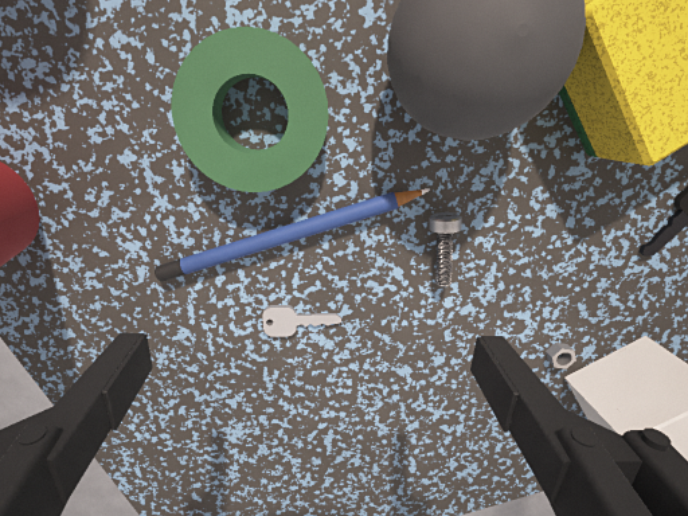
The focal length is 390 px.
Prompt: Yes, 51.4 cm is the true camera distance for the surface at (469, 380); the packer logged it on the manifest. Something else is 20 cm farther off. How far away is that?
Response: 71.4 cm

